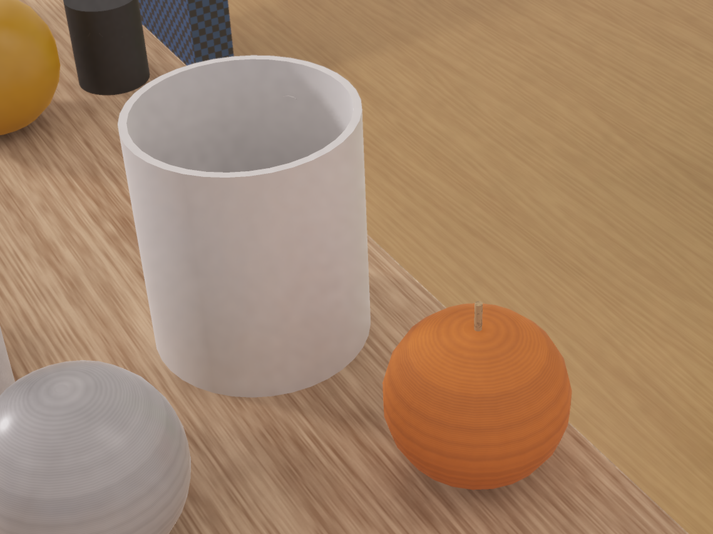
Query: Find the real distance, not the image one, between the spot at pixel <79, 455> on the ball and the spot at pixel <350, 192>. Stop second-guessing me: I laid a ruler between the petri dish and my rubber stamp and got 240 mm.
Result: around 134 mm
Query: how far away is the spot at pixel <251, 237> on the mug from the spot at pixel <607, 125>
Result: around 1549 mm
